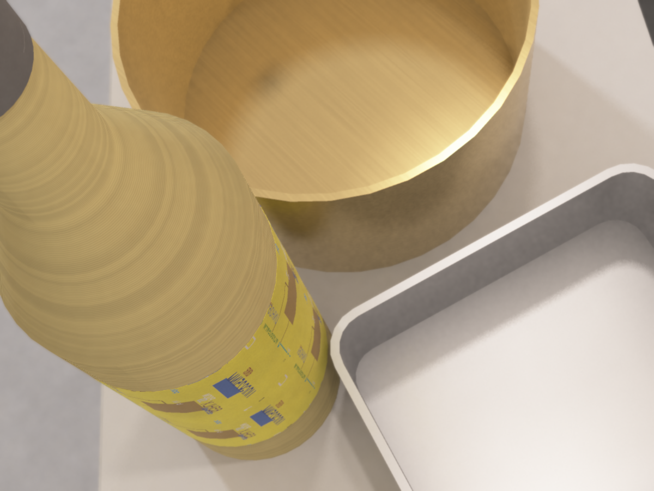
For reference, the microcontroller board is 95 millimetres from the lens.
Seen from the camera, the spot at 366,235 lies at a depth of 440 millimetres.
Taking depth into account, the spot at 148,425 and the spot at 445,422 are 130 millimetres apart.
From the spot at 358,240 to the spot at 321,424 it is 83 millimetres.
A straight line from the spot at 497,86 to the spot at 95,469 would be 1046 millimetres long.
